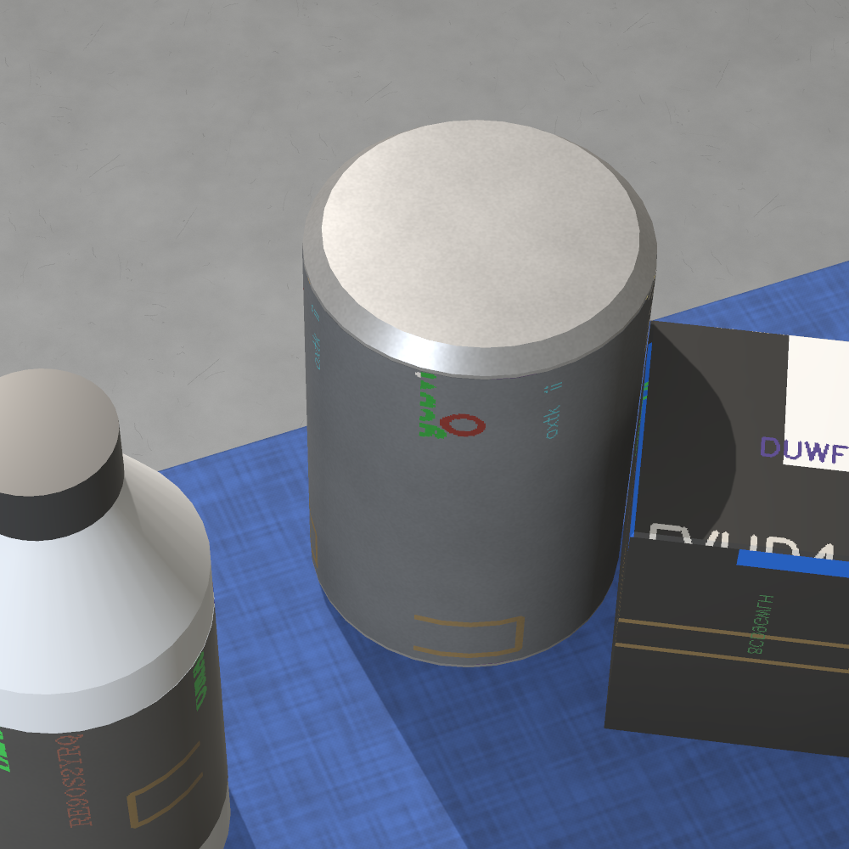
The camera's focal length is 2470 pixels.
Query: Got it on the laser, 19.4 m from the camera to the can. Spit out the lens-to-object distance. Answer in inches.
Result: 19.4 m can't be right. It looks like about 19.4 inches.
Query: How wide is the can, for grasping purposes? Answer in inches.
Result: 2.8 inches.
